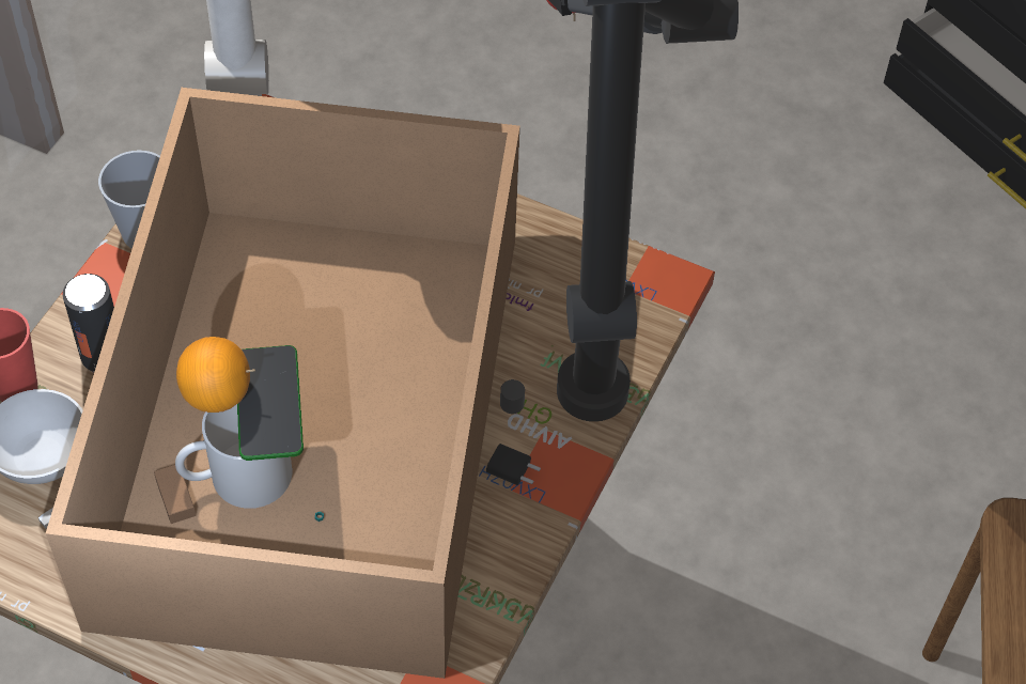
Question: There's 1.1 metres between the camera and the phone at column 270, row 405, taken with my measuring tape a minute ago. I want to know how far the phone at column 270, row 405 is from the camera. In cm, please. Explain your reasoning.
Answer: Distance = 110.0 cm (given)
There's nothing to calculate: the depth is 110.0 cm.
